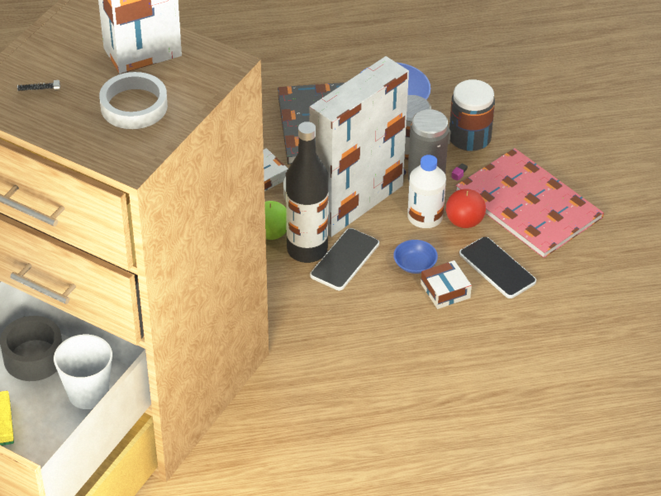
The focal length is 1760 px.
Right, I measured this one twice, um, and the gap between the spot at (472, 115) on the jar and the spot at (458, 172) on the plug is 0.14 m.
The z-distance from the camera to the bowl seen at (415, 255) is 4.05 m.
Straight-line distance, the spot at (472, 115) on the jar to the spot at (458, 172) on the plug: 0.14 m.
